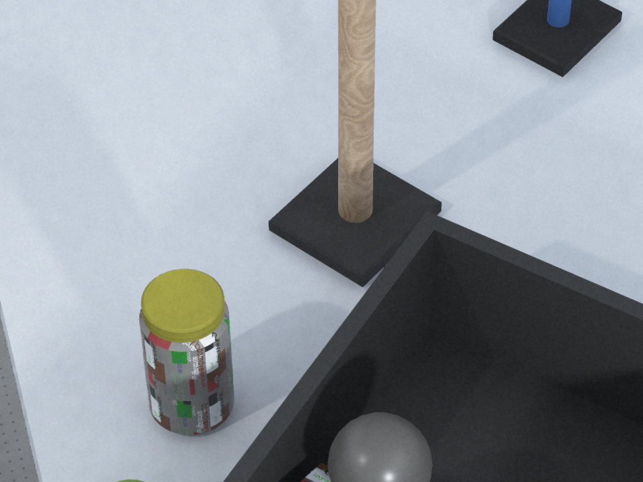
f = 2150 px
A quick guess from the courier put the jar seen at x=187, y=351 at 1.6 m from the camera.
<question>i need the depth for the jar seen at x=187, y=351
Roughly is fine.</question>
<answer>About 1.5 m</answer>
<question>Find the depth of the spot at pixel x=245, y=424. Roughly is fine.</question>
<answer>About 1.6 m</answer>
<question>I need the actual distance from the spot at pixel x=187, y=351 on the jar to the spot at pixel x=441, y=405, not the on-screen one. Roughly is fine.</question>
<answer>About 0.2 m</answer>
